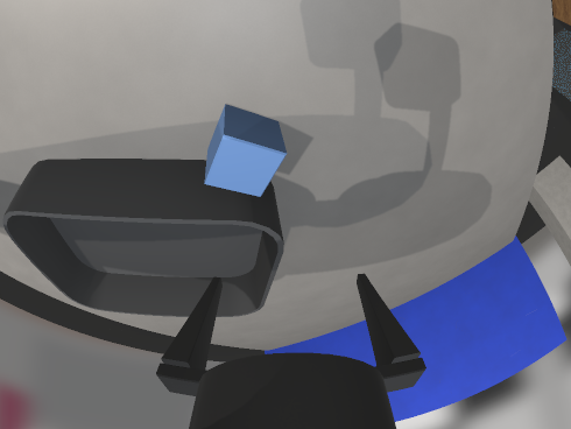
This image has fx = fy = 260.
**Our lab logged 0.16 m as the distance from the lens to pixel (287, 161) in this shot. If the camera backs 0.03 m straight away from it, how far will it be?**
0.19 m

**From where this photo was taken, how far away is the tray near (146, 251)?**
approximately 0.207 m

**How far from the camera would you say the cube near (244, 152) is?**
approximately 0.112 m

